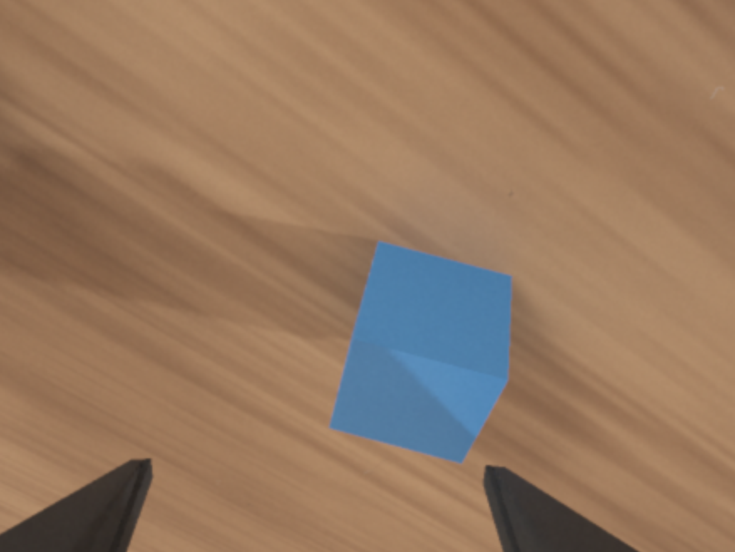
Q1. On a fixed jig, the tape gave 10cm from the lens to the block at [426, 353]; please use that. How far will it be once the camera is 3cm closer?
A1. 7cm

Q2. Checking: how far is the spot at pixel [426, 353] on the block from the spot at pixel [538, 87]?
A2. 3.8cm

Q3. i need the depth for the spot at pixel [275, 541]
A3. 18.9cm

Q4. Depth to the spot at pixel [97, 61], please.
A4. 10.2cm

